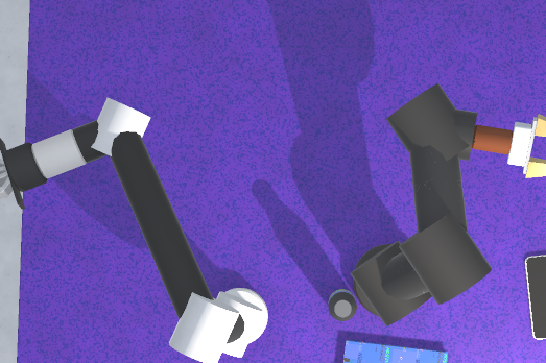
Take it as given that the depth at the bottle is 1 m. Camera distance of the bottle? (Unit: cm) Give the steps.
Depth = 100.0 cm (given)
There's nothing to calculate: the depth is 100.0 cm.
